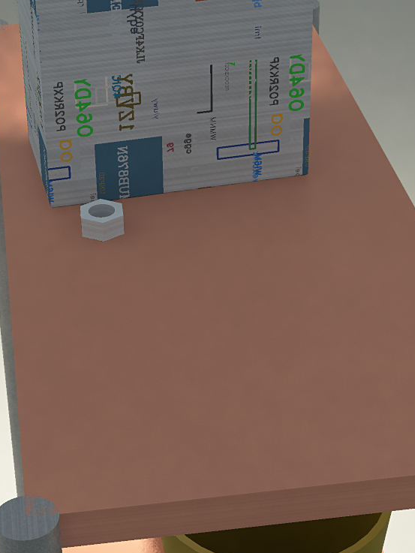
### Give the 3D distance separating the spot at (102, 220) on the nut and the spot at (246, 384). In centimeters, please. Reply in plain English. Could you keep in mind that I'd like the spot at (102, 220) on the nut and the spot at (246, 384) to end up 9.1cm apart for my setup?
10.6cm

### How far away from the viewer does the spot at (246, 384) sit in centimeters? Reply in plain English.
About 48cm.

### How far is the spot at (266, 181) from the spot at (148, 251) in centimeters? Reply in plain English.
The distance is about 7.1cm.

